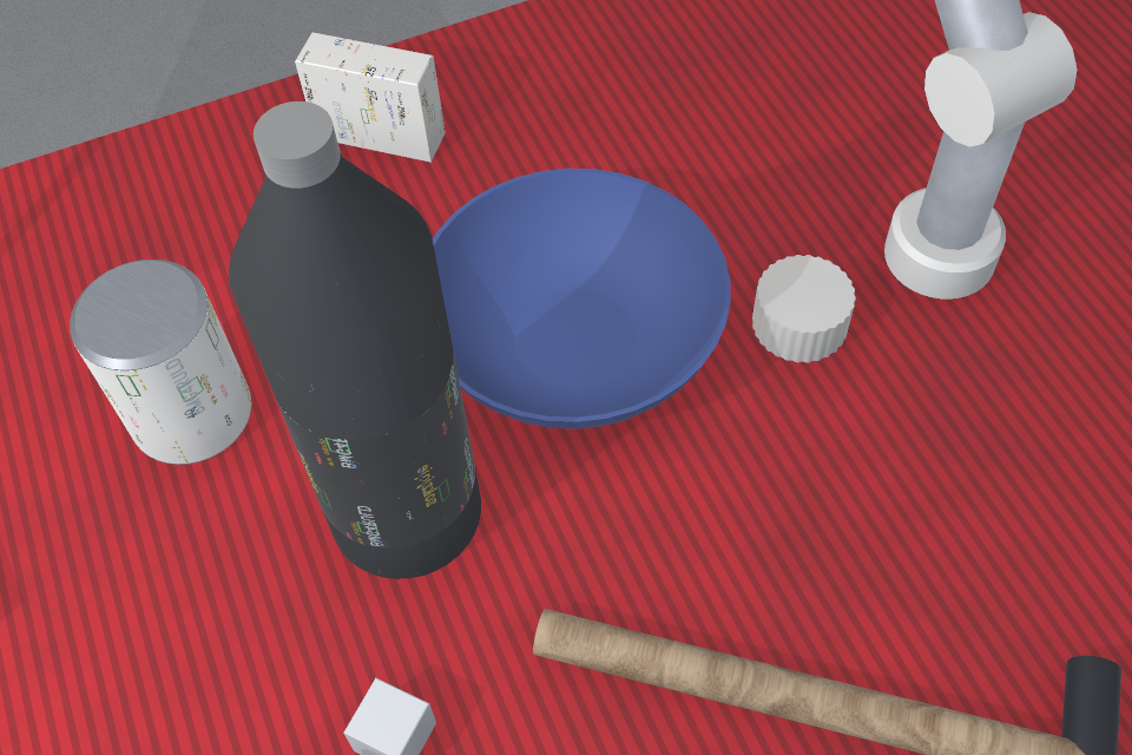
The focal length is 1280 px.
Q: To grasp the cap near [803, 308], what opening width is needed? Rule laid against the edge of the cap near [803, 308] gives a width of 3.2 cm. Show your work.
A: Physical size ≈ 3.2 cm (given)
Answer: 3.2 cm
